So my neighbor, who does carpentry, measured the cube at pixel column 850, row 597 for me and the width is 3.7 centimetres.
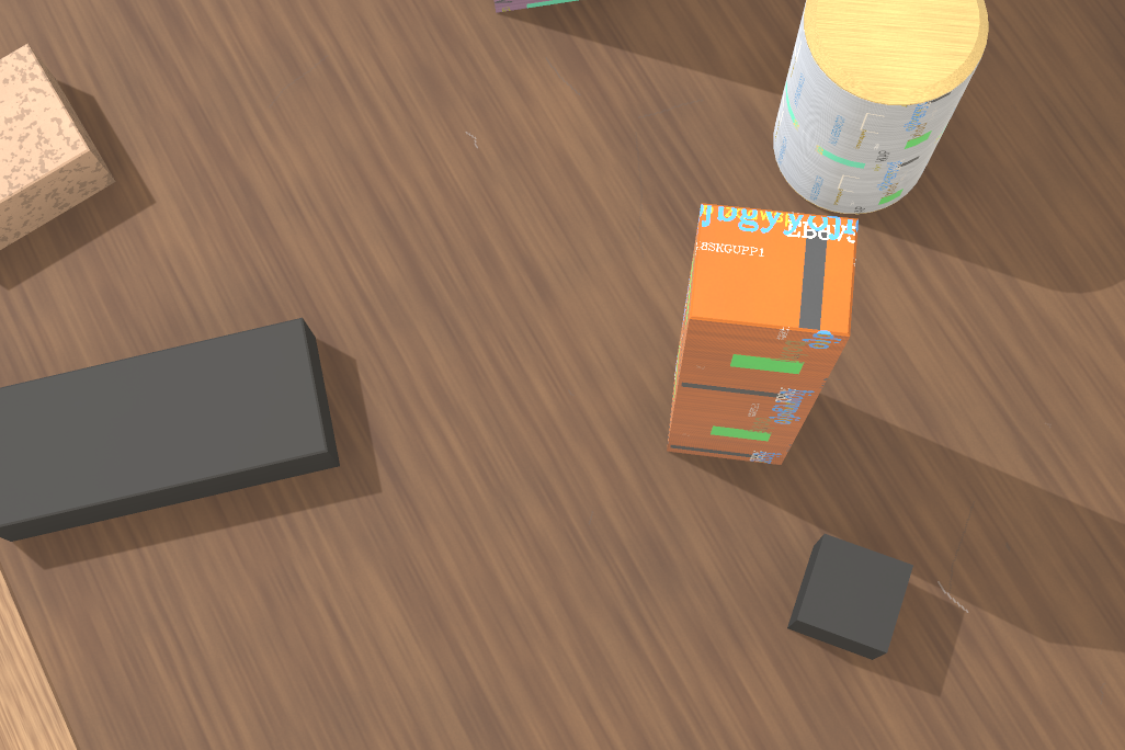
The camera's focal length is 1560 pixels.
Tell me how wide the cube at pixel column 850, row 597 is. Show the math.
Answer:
Physical size ≈ 3.7 cm, as given
Answer: 3.7 cm
